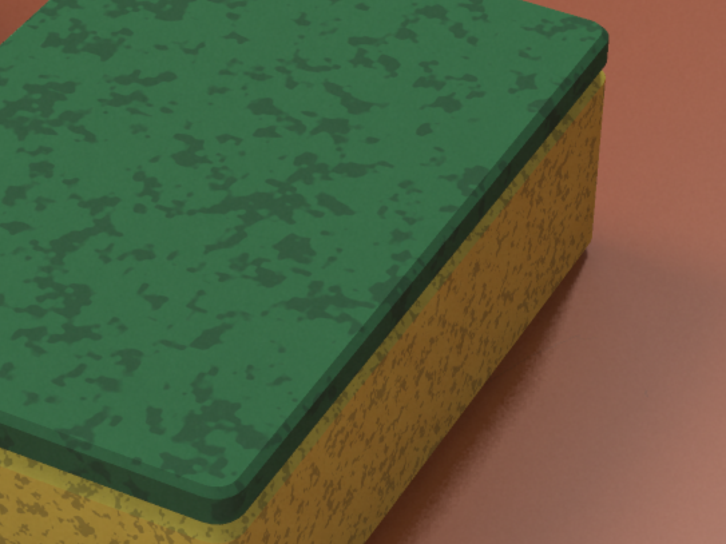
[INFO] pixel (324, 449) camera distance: 39.3 cm
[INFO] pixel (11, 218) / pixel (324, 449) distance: 5.3 cm
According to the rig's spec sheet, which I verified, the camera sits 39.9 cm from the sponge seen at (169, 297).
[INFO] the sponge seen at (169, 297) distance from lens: 39.9 cm
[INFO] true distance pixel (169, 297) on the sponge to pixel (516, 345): 7.3 cm
